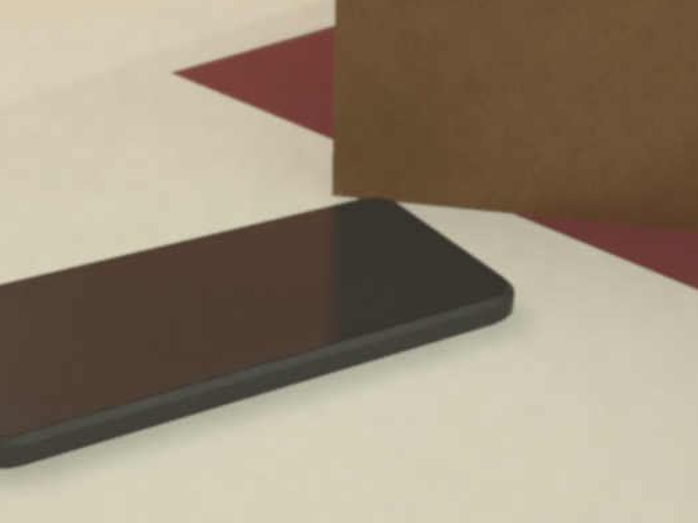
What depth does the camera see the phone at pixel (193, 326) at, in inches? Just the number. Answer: 12.2
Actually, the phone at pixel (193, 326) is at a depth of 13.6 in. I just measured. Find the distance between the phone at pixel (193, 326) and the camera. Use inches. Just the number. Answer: 13.6
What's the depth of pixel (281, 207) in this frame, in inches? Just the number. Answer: 17.1
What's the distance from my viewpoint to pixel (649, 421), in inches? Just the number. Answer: 12.9
